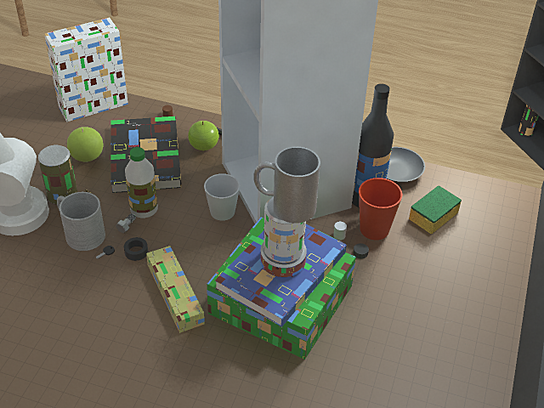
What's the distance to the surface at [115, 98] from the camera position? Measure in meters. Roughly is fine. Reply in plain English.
2 meters from the camera.
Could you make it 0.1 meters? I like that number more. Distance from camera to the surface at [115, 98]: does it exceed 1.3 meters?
yes
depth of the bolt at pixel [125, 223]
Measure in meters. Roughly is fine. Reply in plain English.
It's 1.7 meters away.
